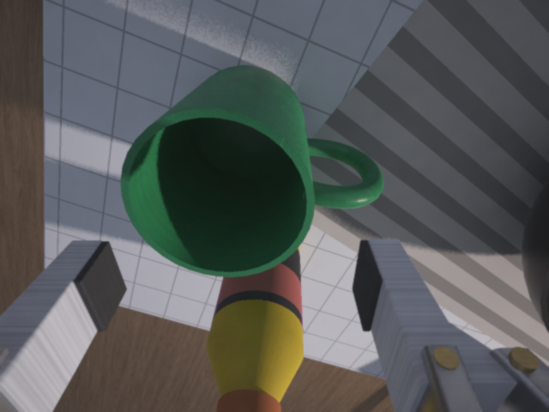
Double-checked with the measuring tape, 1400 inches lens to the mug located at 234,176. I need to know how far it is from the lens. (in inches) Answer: That 1400 inches doesn't fit this picture. I'd estimate 8.6 inches.
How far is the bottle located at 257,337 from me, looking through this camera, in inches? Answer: 6.2 inches
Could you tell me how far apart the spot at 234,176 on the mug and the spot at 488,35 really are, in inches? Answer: 6.5 inches
